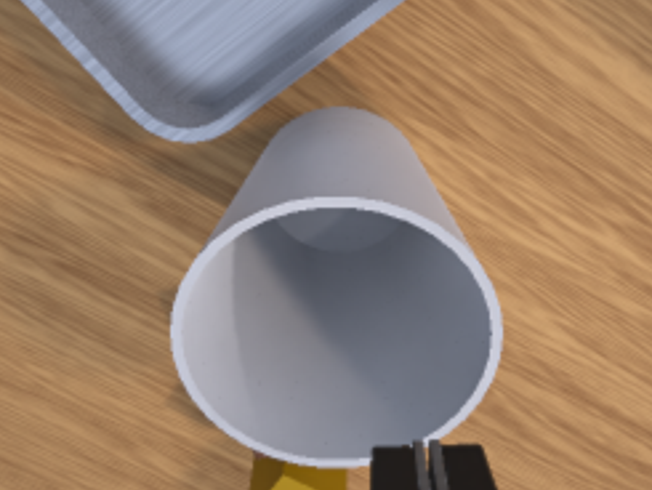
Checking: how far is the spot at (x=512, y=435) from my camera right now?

365 mm

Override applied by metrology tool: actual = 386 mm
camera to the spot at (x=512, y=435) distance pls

386 mm

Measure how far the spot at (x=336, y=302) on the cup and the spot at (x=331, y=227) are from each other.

34 mm

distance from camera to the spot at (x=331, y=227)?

325 mm

